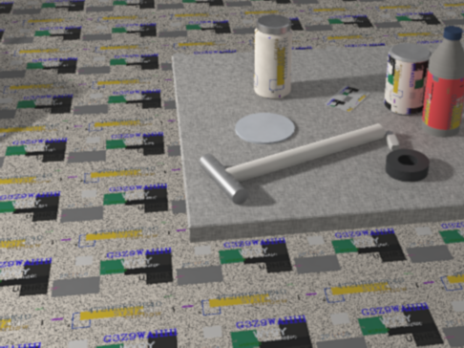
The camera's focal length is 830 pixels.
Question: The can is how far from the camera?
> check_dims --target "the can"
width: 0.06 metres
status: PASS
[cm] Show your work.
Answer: Real size ≈ 6.0 cm (given)
Edge pixels: (387, 76), (426, 82)
Apparent size = √((426 − 387)² + (82 − 76)²) = 39 px
Depth = focal length × real size / apparent size = 830 × 6.0 / 39 = 127.7 cm
